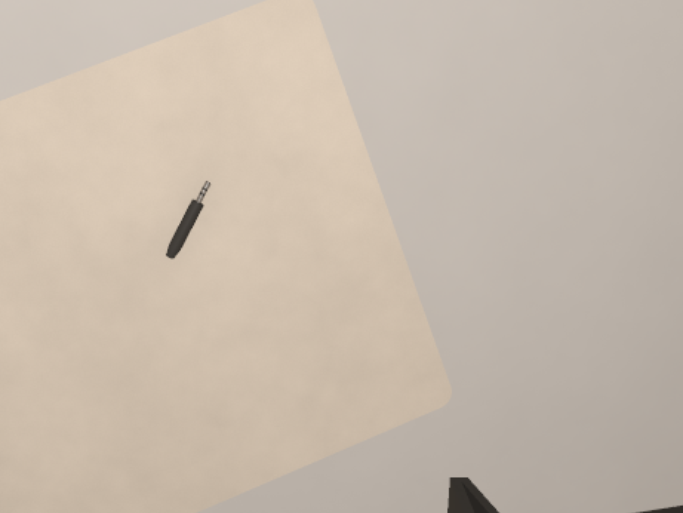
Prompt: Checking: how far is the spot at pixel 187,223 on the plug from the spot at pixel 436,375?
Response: About 19.8 cm.

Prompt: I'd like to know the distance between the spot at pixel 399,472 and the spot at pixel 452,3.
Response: About 31.5 cm.

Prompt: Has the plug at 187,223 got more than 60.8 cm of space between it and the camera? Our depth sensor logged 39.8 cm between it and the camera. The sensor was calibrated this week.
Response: No.

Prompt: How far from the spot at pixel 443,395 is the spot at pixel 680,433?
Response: About 19.3 cm.

